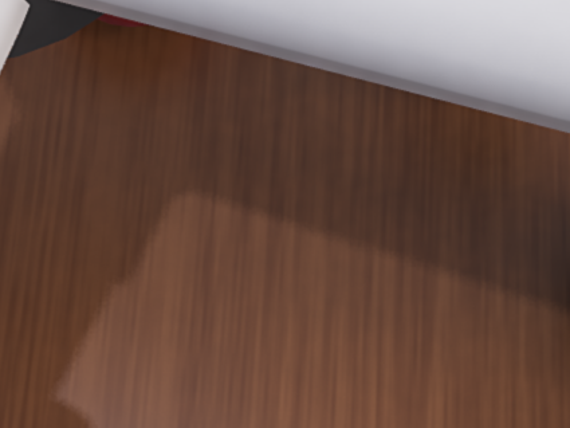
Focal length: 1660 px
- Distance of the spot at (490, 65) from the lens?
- 51.4 centimeters
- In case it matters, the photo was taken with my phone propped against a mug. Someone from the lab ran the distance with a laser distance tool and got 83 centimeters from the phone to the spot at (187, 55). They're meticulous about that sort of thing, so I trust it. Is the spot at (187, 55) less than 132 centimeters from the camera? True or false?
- true
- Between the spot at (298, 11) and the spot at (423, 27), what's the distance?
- 4 centimeters
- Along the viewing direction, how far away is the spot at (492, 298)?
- 79.2 centimeters
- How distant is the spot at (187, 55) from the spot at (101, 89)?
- 4.7 centimeters
